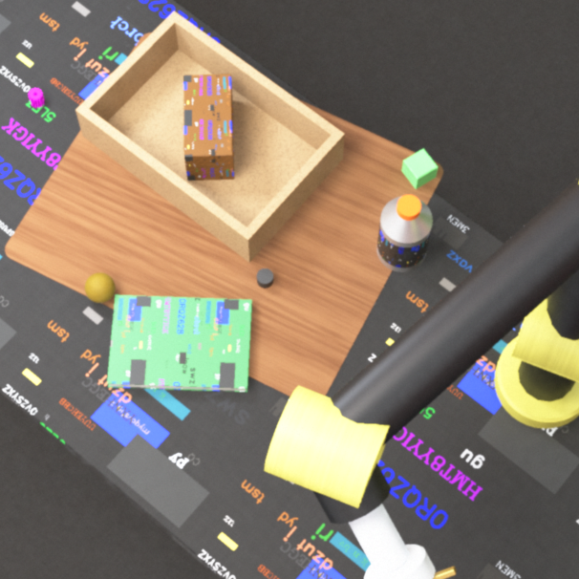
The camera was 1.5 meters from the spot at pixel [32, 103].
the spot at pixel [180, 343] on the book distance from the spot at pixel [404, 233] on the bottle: 0.23 meters.
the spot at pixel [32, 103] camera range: 1.5 meters.
